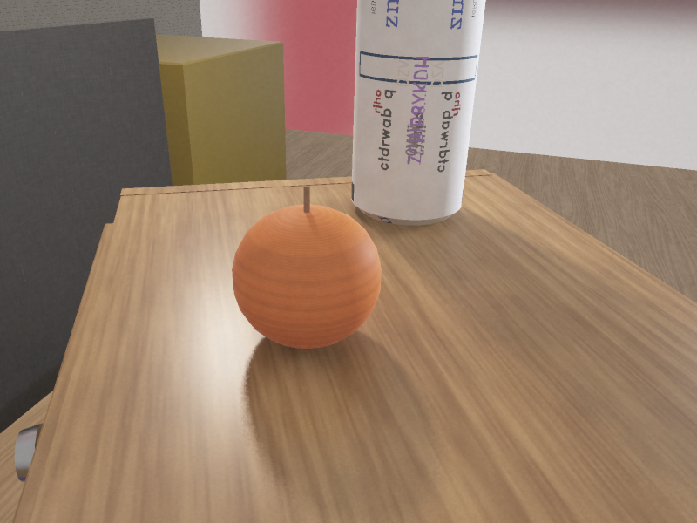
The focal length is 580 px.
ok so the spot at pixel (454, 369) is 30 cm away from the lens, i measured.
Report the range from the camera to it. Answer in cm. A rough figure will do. 30 cm
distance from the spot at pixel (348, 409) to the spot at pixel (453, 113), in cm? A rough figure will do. 26 cm
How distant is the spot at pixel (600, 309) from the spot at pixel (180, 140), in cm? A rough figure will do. 160 cm
